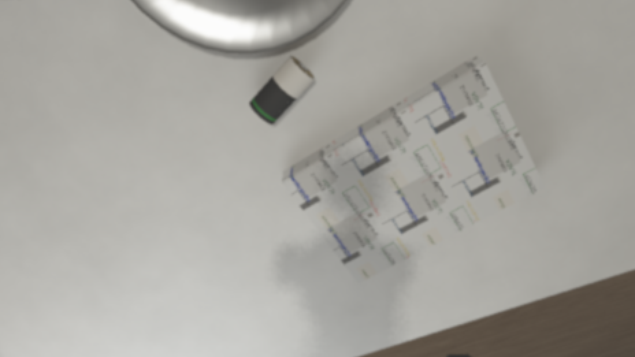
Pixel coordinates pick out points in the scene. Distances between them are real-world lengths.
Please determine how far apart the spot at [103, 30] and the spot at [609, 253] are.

roughly 19.6 inches

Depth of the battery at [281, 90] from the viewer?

roughly 14.5 inches

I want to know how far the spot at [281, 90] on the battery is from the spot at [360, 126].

roughly 3 inches

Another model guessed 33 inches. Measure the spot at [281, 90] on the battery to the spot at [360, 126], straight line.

roughly 3 inches

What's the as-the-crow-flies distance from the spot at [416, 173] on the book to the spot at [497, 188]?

roughly 2.8 inches

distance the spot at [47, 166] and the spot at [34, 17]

roughly 4.9 inches

